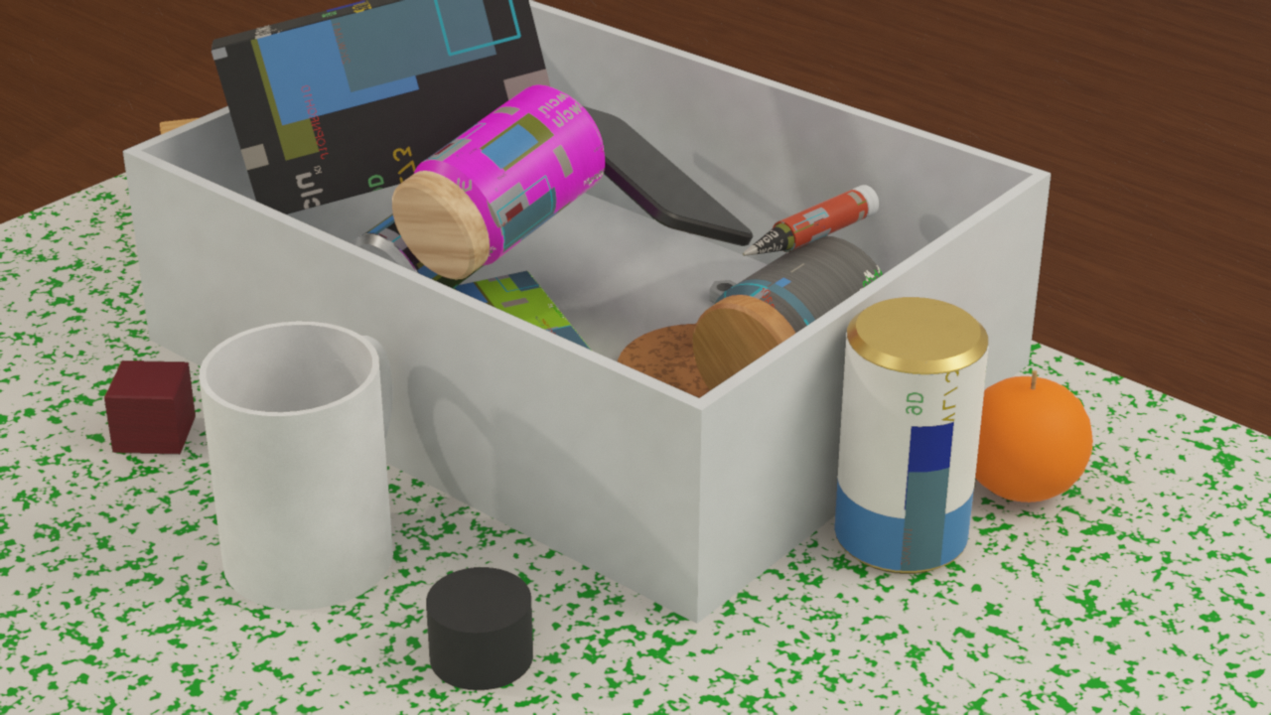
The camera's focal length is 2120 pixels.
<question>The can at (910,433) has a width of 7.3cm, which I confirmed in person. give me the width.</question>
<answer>7.3cm</answer>
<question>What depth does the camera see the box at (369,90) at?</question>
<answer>130.6cm</answer>
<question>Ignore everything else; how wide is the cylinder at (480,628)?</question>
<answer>5.3cm</answer>
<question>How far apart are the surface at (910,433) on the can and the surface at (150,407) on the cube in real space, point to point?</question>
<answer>45.1cm</answer>
